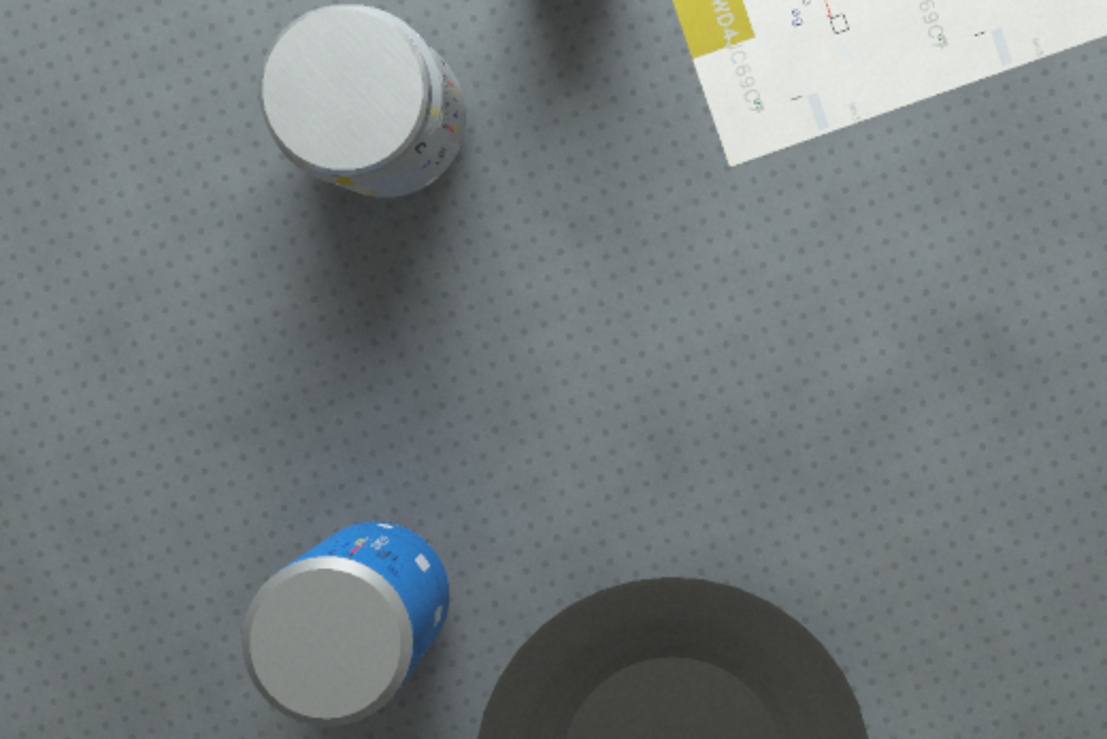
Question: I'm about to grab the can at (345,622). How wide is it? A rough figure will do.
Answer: 6cm or so.

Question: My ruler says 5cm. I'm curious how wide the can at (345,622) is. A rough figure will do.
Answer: 5cm

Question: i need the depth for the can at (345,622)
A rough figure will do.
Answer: The depth is 57cm.

